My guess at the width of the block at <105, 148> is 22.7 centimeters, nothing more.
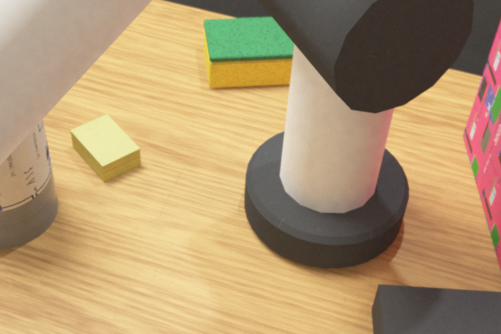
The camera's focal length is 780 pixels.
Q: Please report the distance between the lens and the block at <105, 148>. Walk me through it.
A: True span ≈ 3.8 cm
Endpoints: (87, 163), (123, 132)
Span in pixels = sqrt((123 - 87)^2 + (163 - 132)^2) = 48 px
Depth = focal length * true span / span in pixels = 780 * 3.8 / 48 = 61.8 cm
